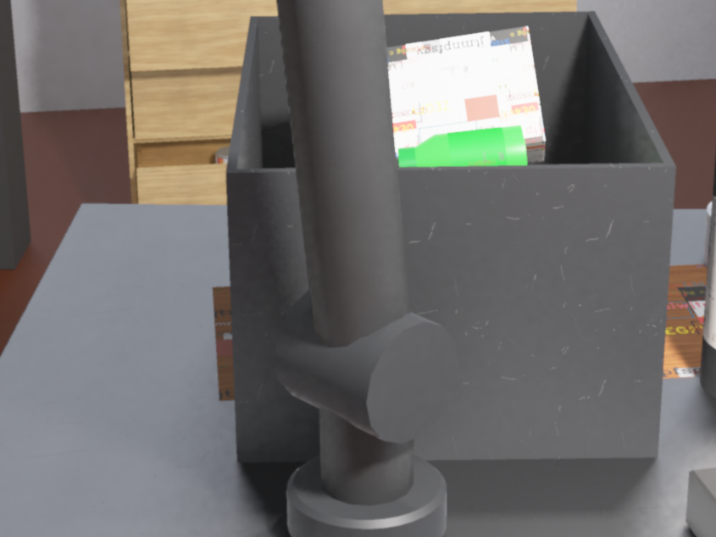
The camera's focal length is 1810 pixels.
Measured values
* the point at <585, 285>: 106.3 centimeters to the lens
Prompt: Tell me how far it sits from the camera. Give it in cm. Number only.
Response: 106.3

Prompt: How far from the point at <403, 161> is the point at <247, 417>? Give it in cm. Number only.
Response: 20.5

